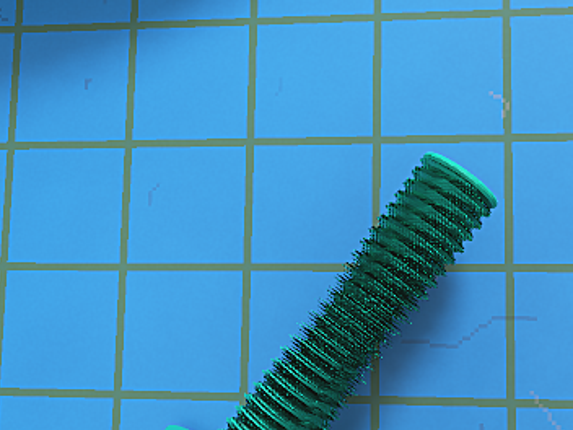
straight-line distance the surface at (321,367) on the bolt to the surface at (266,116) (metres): 0.05
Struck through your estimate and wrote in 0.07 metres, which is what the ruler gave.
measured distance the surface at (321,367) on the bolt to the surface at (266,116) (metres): 0.07
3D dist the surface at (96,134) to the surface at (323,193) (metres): 0.06
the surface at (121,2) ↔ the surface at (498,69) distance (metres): 0.1
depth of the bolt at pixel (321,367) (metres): 0.2
